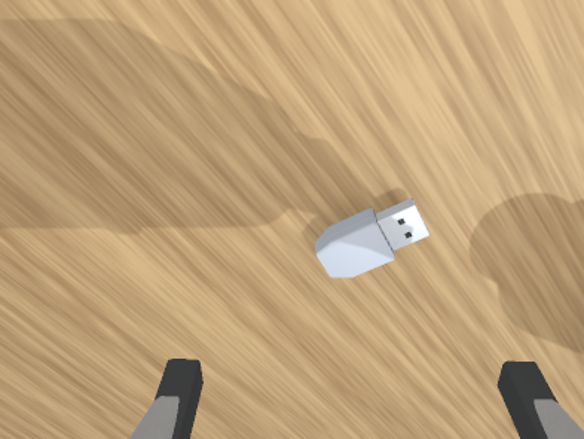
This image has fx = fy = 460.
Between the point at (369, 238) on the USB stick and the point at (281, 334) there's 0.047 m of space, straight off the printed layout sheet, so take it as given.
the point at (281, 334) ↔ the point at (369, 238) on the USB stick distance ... 0.047 m.
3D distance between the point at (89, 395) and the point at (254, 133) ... 0.109 m.
